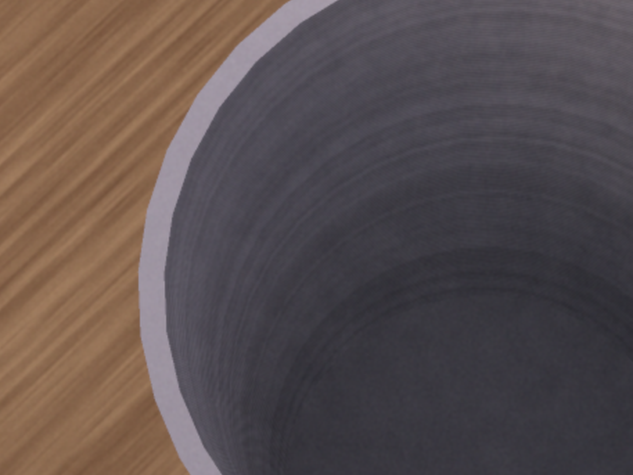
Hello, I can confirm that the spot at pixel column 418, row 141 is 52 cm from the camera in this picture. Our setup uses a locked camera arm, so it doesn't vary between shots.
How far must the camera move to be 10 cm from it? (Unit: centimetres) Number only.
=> 42
